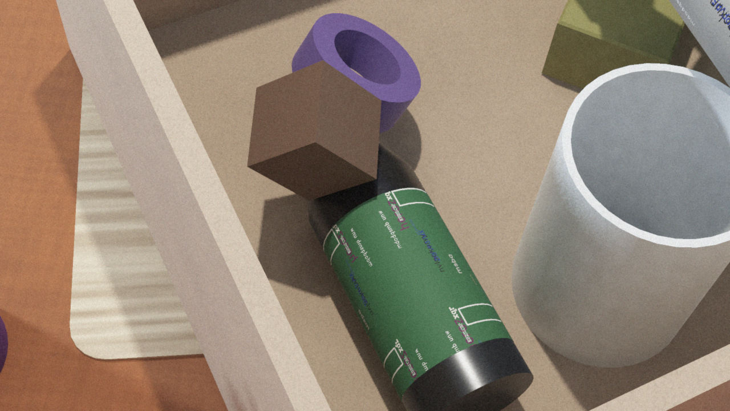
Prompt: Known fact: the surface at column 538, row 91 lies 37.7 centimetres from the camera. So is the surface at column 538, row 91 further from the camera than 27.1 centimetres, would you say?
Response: yes

